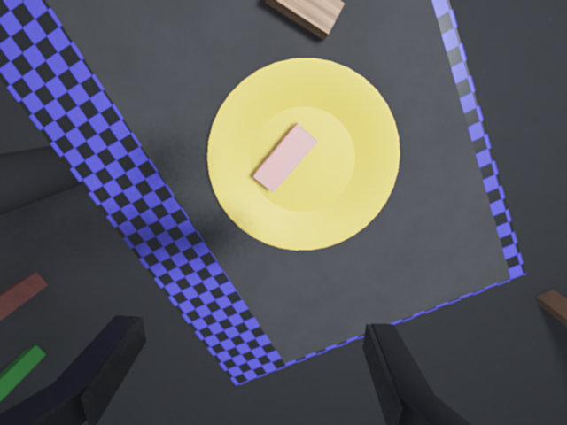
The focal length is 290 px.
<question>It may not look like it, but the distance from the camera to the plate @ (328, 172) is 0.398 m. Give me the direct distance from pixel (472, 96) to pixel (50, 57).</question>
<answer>0.523 m</answer>
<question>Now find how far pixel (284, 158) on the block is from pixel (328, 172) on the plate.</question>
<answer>0.071 m</answer>
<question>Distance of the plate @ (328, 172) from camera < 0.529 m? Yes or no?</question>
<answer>yes</answer>
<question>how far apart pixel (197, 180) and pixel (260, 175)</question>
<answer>0.098 m</answer>
